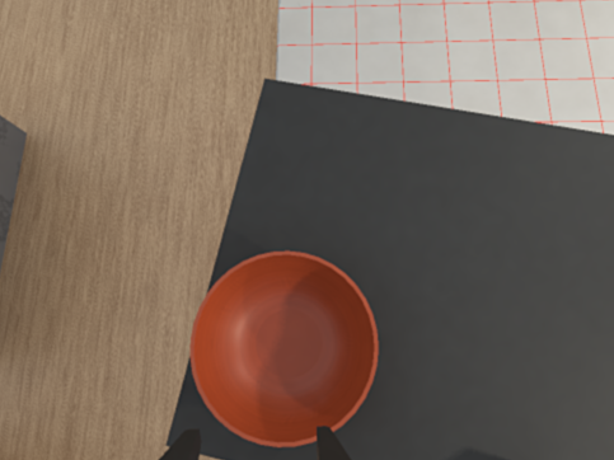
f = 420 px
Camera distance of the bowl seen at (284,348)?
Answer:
365 mm
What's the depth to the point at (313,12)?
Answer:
455 mm
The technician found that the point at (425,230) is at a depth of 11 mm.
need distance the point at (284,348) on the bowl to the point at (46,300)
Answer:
1283 mm
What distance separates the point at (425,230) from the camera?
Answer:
Roughly 389 mm. The 11 mm figure must have the wrong number or unit.
